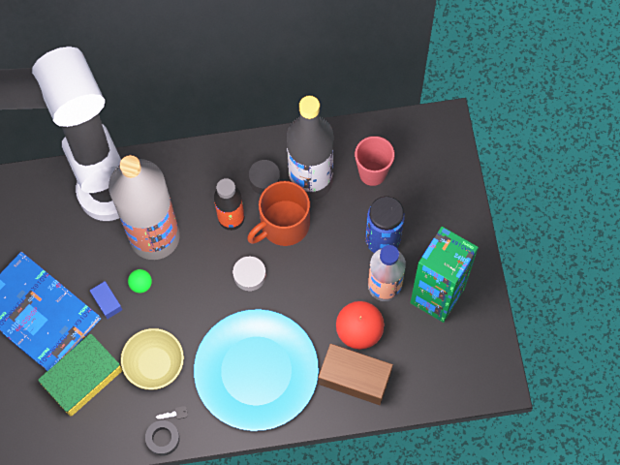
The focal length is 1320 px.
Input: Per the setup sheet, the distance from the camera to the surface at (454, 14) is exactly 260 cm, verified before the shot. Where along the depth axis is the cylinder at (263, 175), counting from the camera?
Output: 174 cm.
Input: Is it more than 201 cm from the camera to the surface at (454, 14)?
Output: Yes.
